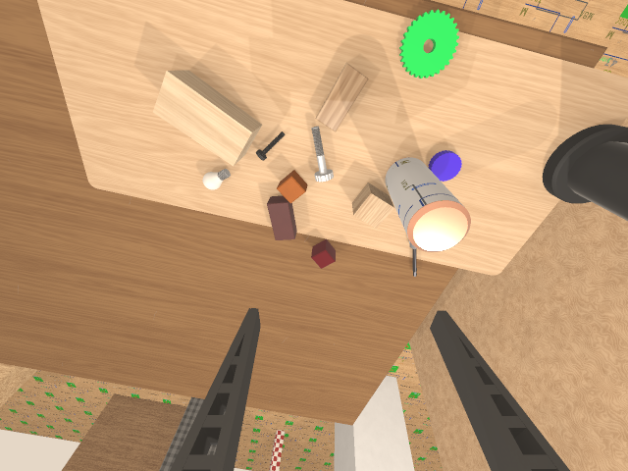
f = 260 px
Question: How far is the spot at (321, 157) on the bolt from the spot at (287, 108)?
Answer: 6.8 centimeters

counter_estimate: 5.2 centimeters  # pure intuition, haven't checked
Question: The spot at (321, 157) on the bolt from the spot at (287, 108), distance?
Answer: 6.8 centimeters

